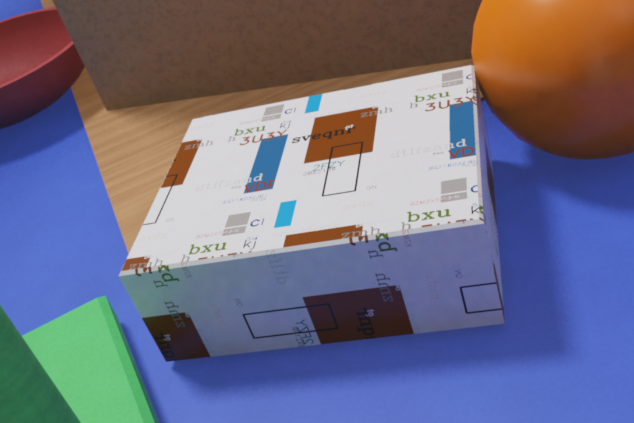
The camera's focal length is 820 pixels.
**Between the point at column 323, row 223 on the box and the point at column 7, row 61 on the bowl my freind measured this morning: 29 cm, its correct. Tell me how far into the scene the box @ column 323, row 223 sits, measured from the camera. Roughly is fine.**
roughly 19 cm

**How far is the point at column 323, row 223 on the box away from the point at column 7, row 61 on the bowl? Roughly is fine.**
29 cm

